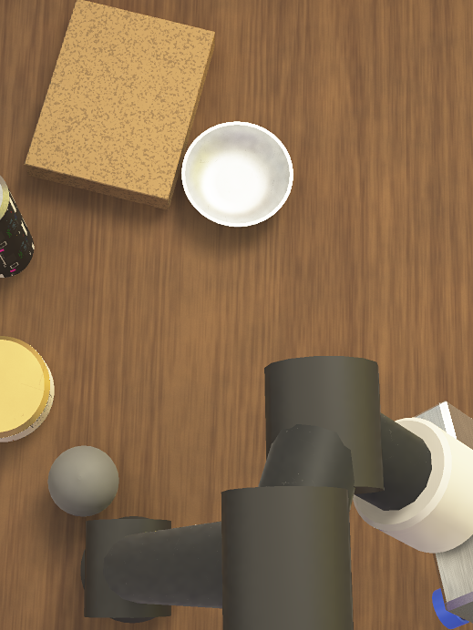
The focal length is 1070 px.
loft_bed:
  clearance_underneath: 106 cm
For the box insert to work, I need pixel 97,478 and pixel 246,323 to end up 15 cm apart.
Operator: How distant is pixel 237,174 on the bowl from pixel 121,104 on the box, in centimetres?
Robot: About 11.8 cm apart.
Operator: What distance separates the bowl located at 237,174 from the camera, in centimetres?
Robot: Close to 95 cm.
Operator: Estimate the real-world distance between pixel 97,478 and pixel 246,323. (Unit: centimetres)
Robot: It's about 19.1 cm.
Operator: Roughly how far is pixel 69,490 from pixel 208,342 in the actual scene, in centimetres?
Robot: The distance is about 17.8 cm.
